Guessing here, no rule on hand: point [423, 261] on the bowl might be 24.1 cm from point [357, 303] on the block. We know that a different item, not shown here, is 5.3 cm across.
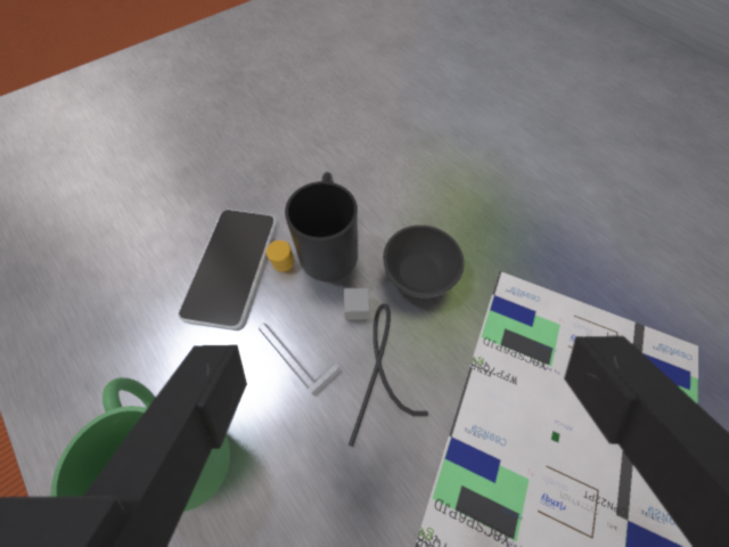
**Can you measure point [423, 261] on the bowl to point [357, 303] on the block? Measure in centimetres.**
9.8

